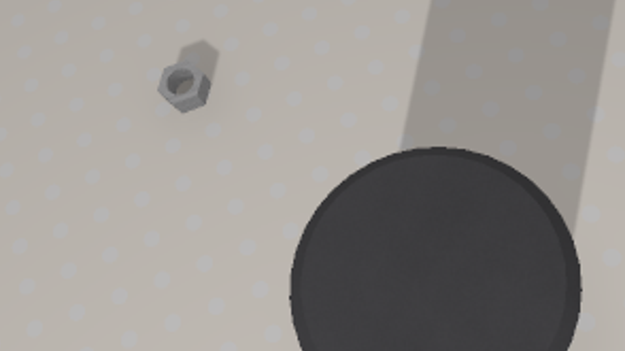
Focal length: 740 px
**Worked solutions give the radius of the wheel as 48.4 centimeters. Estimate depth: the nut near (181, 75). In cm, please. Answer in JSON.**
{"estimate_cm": 34.8}

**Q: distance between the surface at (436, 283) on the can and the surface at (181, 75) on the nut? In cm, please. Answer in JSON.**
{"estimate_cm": 20.3}

